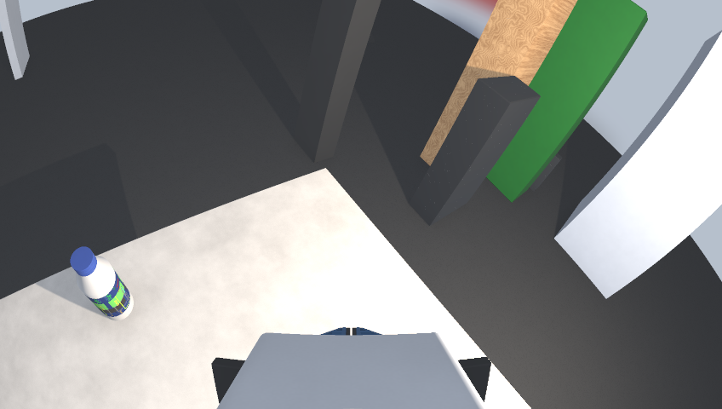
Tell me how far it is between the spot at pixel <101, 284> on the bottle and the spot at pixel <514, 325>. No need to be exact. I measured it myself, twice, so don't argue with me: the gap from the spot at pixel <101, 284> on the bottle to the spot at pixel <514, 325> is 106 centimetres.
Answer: 106 centimetres
